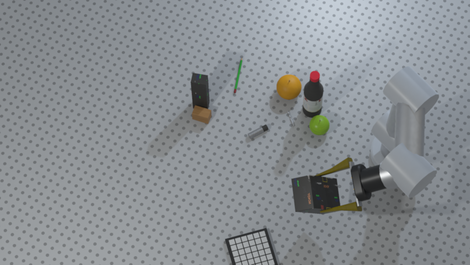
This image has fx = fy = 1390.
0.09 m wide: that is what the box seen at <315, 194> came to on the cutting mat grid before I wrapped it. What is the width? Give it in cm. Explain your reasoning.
Physical size ≈ 9.0 cm (given)
So the width is 9.0 cm.
